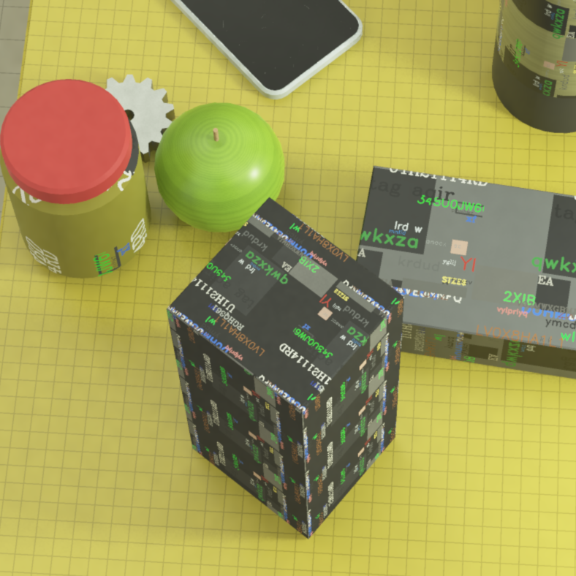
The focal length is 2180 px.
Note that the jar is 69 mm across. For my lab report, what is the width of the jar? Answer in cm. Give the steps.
Real size = 6.9 cm, as given
There's nothing to calculate: the width is 6.9 cm.
